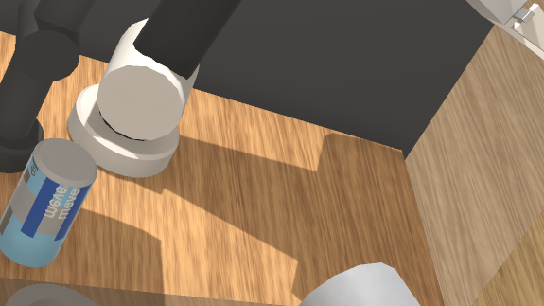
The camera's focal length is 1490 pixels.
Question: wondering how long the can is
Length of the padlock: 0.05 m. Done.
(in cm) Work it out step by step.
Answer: Distance ≈ 145.5 cm
Endpoints: (15, 262), (75, 143)
Apparent size = √((75 - 15)² + (262 - 143)²) = 133 px
True size = distance · apparent size / focal length = 145.5 · 133 / 1490 = 13.0 cm
